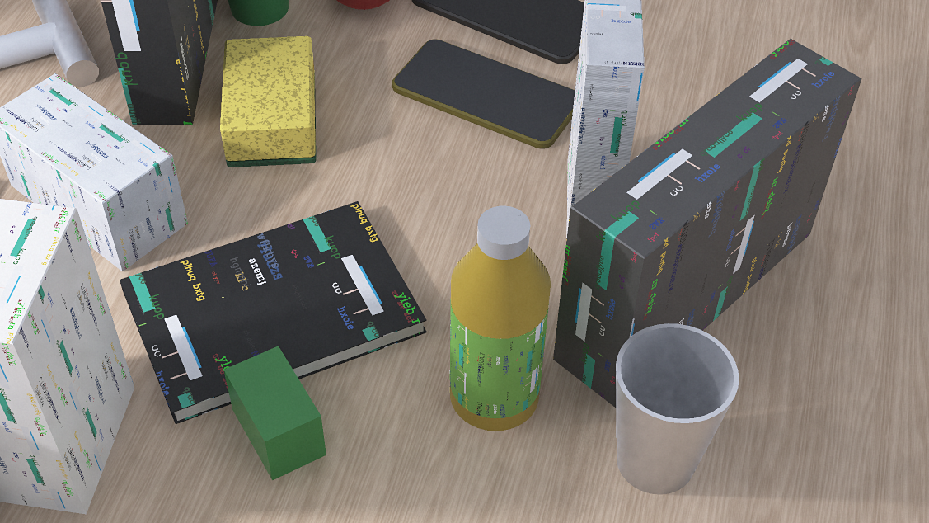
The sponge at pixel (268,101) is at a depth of 98 cm.
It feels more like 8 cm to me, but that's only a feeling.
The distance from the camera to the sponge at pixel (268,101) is 98 cm.
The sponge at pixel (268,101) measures 7 cm across.
